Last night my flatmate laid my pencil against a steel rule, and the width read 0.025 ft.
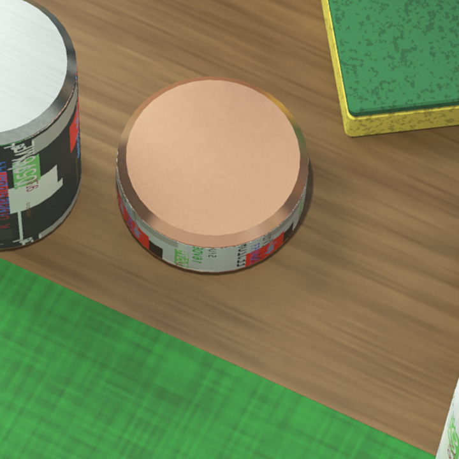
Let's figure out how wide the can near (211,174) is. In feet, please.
0.3 ft
